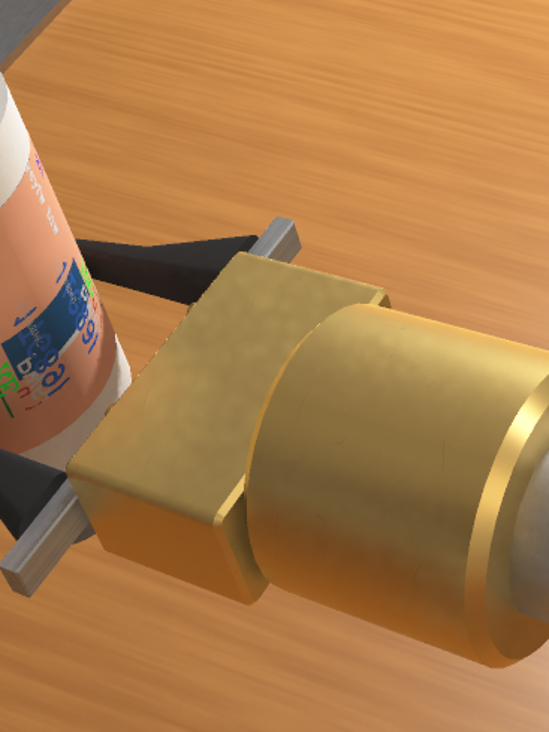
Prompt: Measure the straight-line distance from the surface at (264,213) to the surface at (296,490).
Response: Roughly 524 millimetres.

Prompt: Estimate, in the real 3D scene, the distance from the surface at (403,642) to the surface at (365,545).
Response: Roughly 347 millimetres.

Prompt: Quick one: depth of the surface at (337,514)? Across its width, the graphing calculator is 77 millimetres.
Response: Roughly 348 millimetres.

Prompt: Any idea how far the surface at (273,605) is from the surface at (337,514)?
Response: Roughly 358 millimetres.

